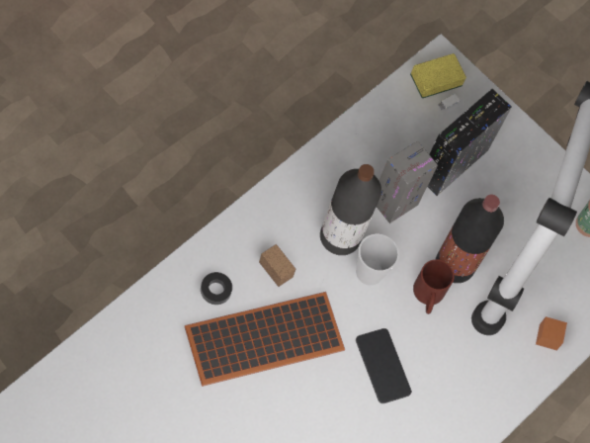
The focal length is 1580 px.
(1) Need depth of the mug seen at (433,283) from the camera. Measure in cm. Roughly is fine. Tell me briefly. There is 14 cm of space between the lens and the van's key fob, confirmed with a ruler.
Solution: About 328 cm.
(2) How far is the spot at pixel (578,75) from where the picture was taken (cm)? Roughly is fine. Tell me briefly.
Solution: 429 cm.
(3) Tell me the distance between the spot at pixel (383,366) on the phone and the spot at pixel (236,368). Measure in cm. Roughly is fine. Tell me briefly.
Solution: About 30 cm apart.
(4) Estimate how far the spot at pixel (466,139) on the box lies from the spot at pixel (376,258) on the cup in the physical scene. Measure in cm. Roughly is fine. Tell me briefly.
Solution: Just about 31 cm.
